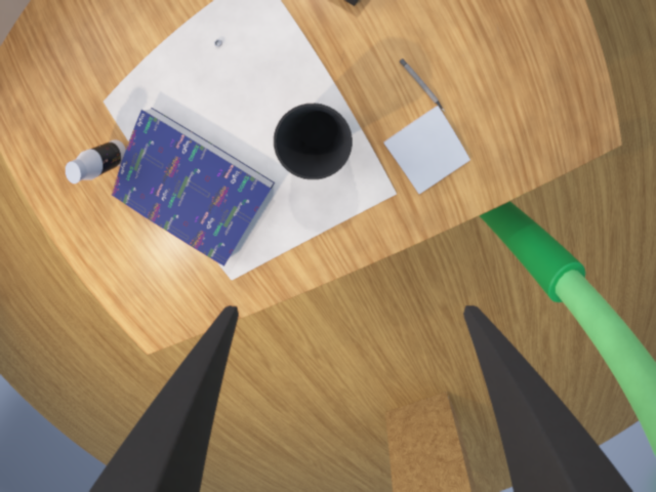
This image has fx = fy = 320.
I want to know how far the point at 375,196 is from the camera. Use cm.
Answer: around 44.1 cm
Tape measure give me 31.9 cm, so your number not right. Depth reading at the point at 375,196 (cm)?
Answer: 31.9 cm
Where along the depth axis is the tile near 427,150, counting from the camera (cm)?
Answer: around 29.2 cm
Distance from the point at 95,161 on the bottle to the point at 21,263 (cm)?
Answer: around 139.3 cm
